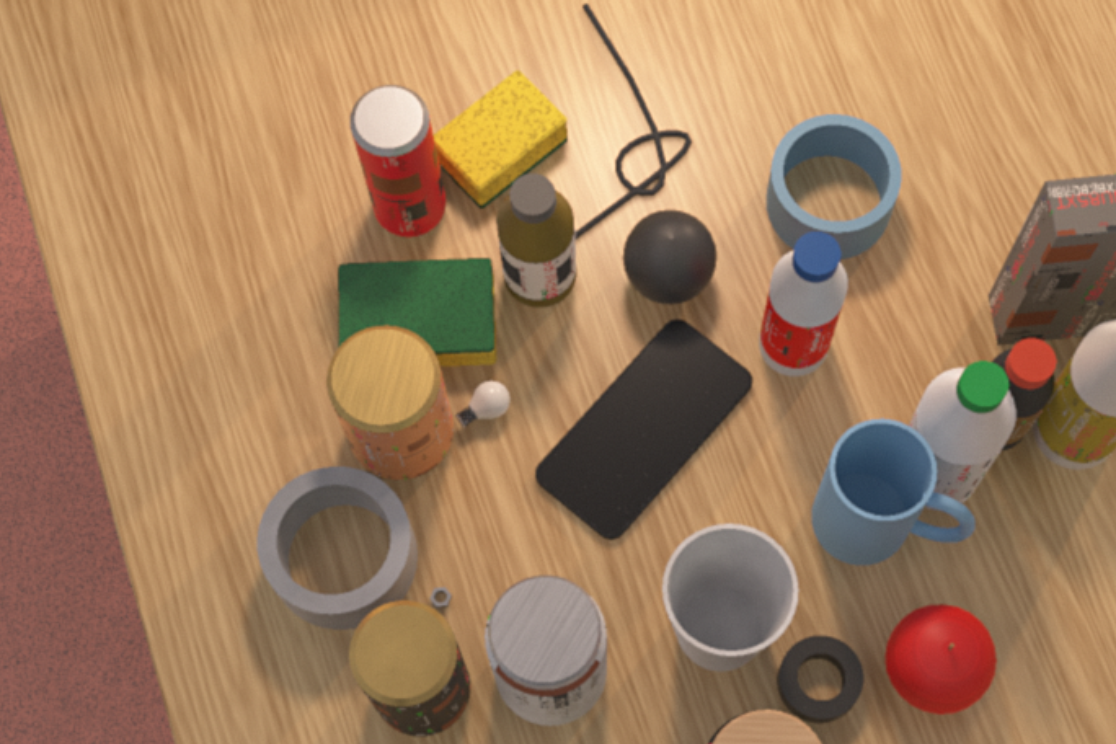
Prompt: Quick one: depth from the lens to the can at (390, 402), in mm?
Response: The scene depth at the can at (390, 402) is 1167 mm.

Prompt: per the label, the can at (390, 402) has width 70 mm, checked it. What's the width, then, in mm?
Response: In reality, the can at (390, 402) is 70 mm wide.

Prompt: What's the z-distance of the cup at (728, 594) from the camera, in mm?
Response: The depth of the cup at (728, 594) is 1240 mm.

